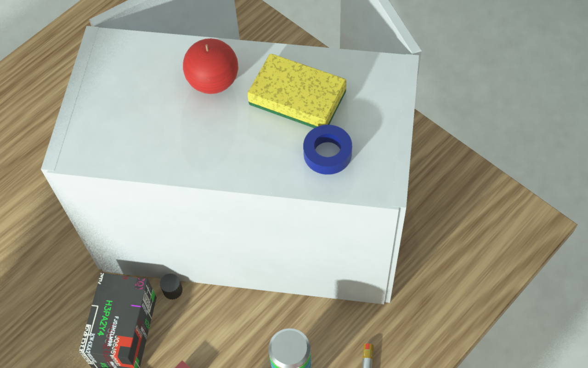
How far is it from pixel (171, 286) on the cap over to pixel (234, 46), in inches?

14.4

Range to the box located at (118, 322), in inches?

46.7

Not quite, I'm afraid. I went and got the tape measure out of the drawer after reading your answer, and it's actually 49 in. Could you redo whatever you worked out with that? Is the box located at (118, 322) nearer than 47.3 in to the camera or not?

no

